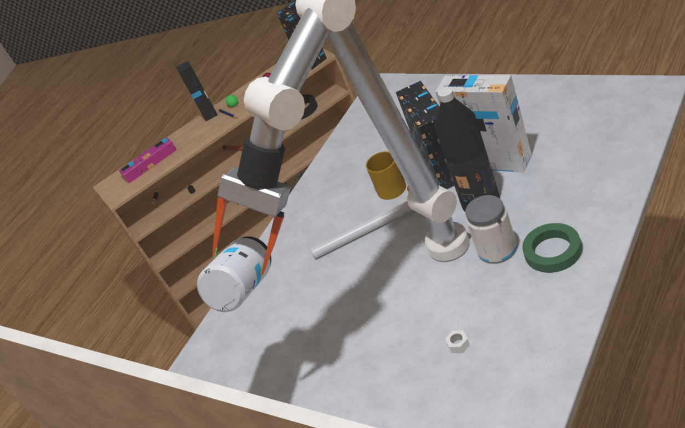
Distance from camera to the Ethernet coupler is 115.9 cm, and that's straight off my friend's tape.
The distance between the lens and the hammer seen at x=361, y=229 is 196.7 cm.
